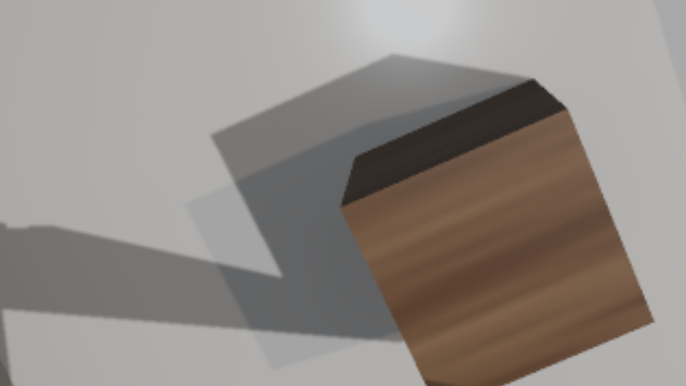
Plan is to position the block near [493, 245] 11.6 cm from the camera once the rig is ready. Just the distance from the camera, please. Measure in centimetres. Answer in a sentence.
The depth of the block near [493, 245] is 10.3 cm.
